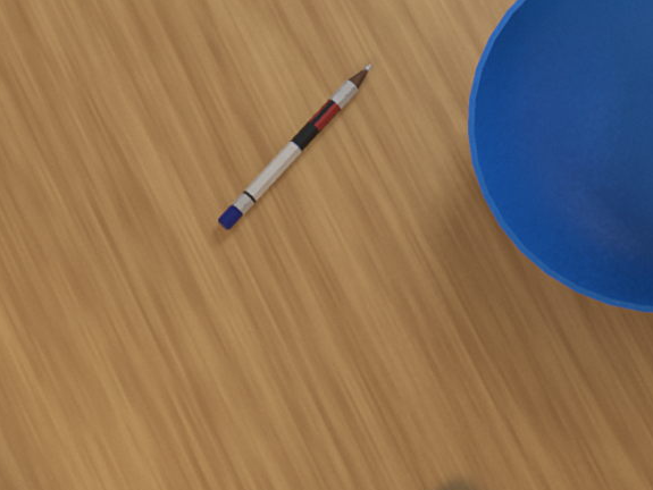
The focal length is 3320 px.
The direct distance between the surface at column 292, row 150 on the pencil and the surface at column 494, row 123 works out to 0.1 m.
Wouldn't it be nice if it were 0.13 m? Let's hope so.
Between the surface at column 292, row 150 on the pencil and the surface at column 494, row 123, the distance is 0.1 m.
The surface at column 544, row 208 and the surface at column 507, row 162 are 0.03 m apart.
